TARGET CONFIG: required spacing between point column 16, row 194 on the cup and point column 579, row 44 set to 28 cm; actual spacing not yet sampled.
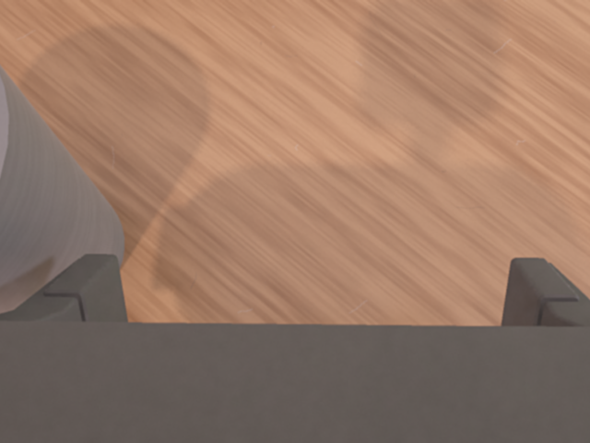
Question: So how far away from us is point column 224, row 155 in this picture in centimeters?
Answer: It's roughly 20.8 cm from the lens.

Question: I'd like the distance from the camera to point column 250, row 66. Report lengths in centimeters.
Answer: About 21.9 cm from the camera.

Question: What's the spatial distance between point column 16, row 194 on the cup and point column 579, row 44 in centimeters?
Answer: They're about 22.8 cm apart.

